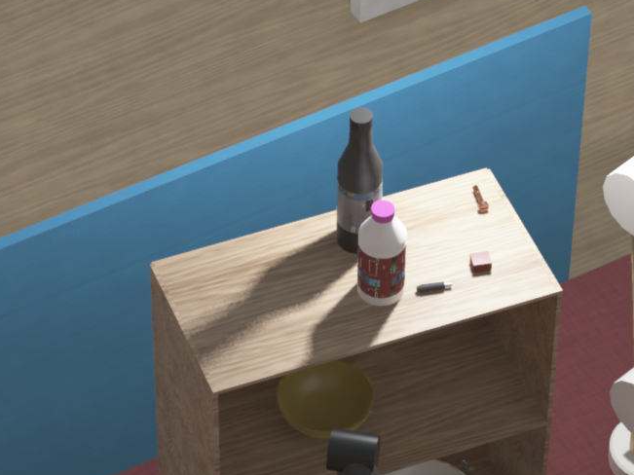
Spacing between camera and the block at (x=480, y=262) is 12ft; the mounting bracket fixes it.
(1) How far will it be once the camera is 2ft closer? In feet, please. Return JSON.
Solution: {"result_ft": 10}
